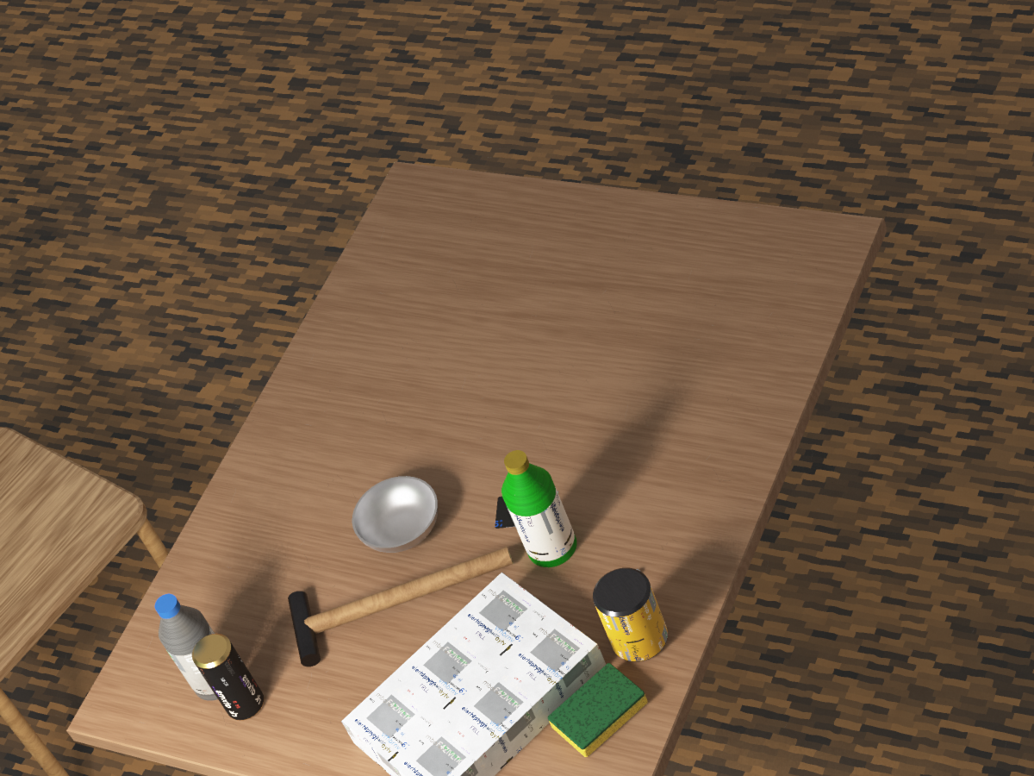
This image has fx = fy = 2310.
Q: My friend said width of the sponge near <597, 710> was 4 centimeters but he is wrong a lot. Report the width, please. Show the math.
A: Distance ≈ 288.5 cm
Edges: (579, 689), (616, 730)
Span in the image = √((616 - 579)² + (730 - 689)²) = 55 px
Actual span = distance · span in the image / focal length = 288.5 · 55 / 2310 = 6.9 cm
